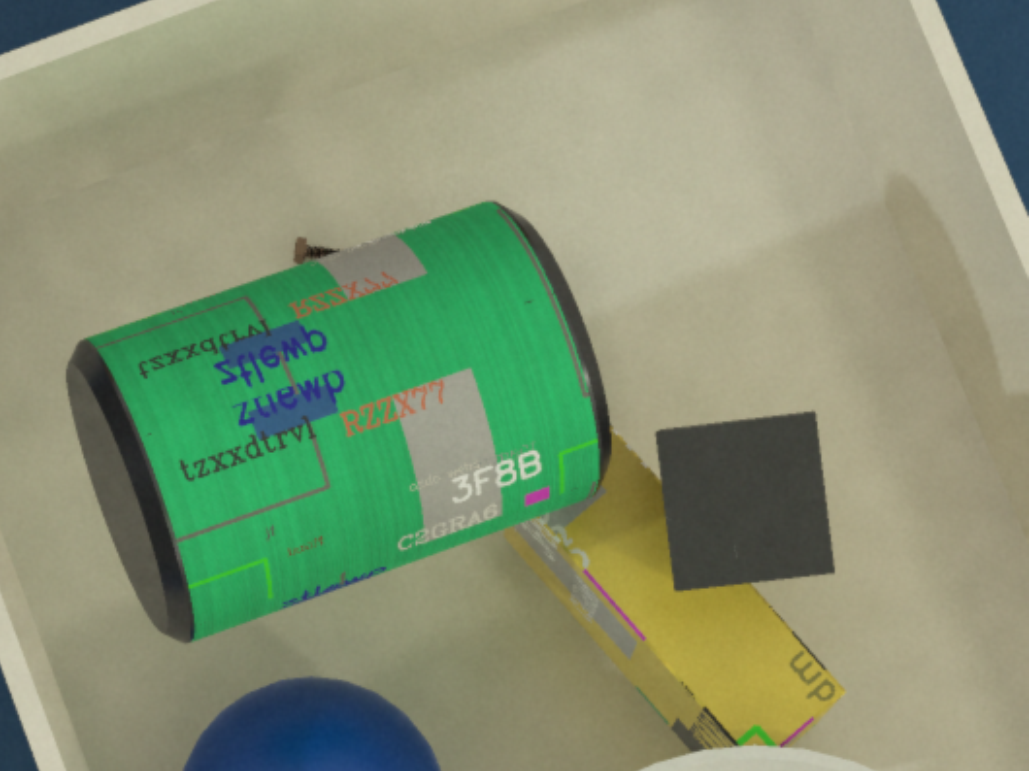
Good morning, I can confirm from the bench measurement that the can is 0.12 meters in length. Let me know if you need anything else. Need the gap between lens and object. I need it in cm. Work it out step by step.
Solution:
True span: about 12.0 cm (from the question)
Endpoints: (99, 504), (586, 332)
Span in the image = sqrt((586 - 99)^2 + (504 - 332)^2) = 516 px
Focal length: about 3850 px
Depth = focal length * true span / span in the image = 3850 * 12.0 / 516 = 89.5 cm
